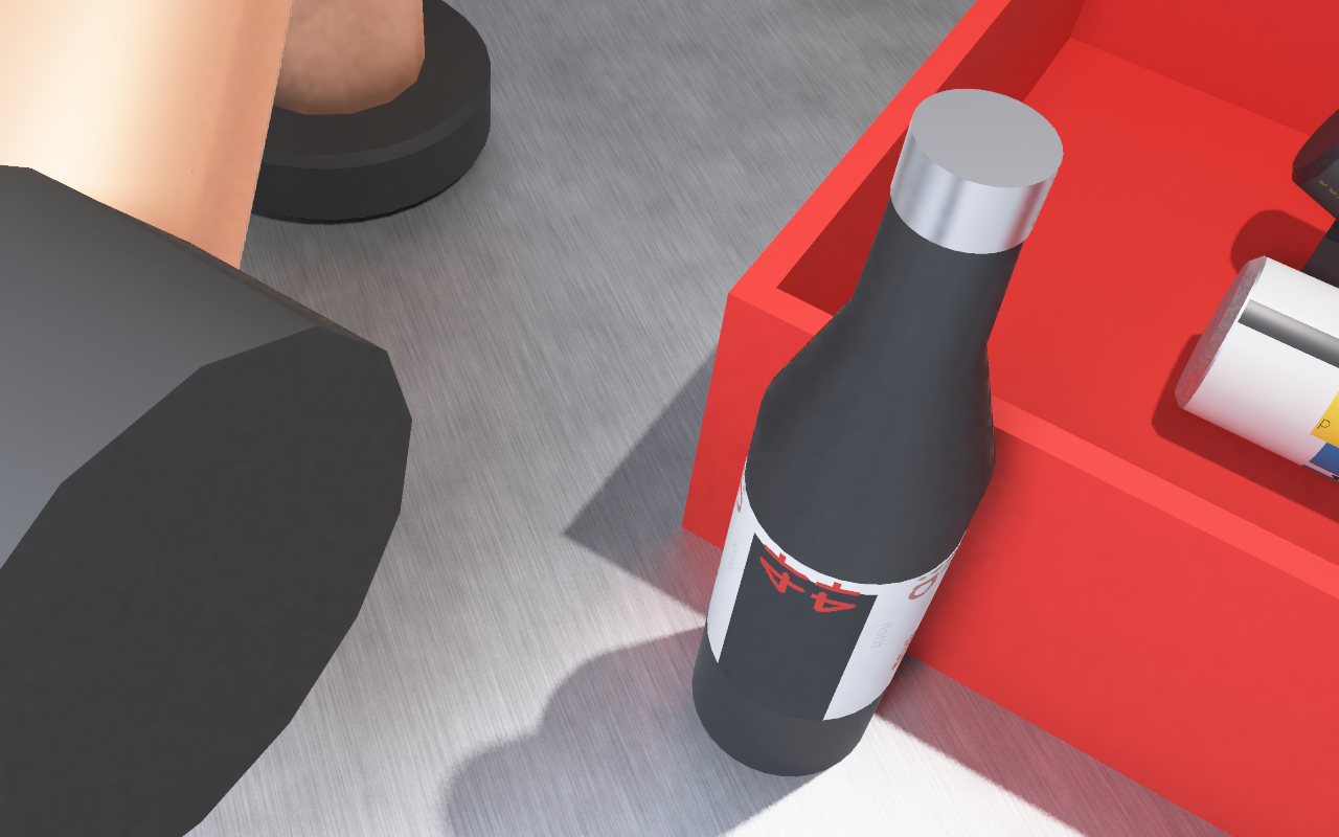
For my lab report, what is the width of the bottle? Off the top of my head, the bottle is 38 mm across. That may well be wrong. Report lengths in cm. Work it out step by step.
Distance ≈ 31.4 cm
Edge pixels: (773, 379), (988, 485)
Span in the image = √((988 - 773)² + (485 - 379)²) = 240 px
Focal length ≈ 1290 px
Actual span = distance · span in the image / focal length = 31.4 · 240 / 1290 = 5.8 cm
